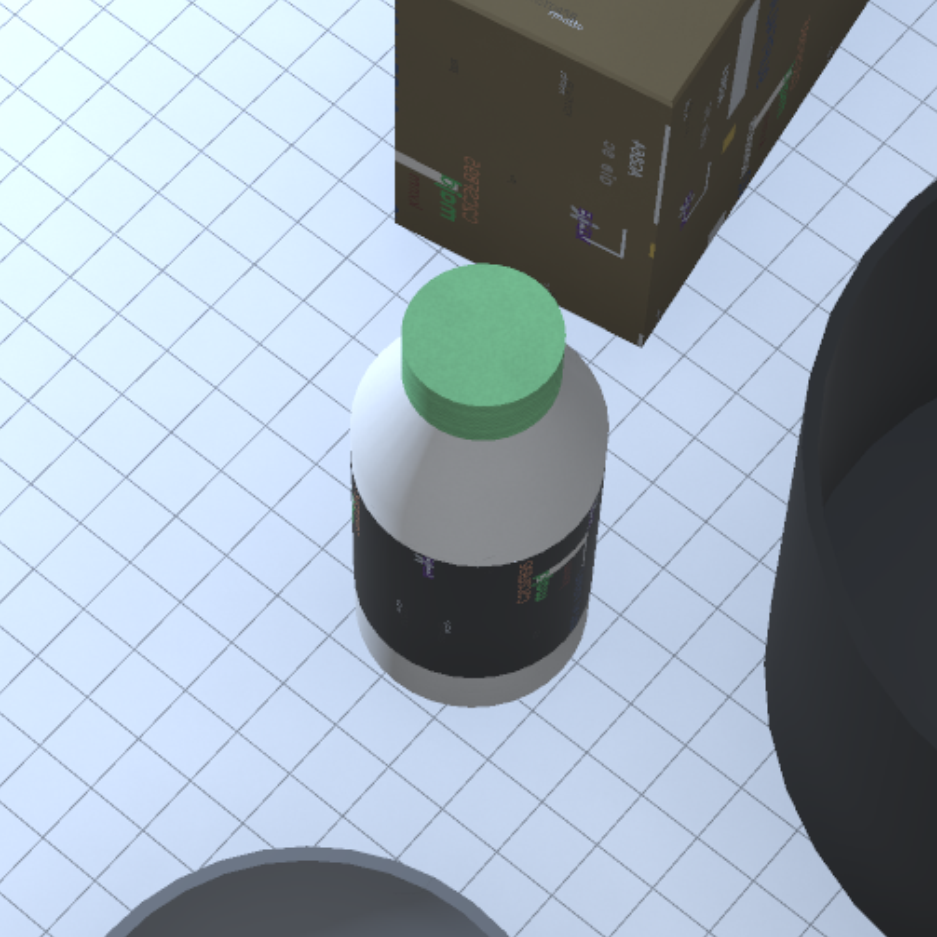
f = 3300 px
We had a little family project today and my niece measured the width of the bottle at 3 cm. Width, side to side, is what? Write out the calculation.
Actual size = 3.0 cm (from the question)
Answer: 3.0 cm
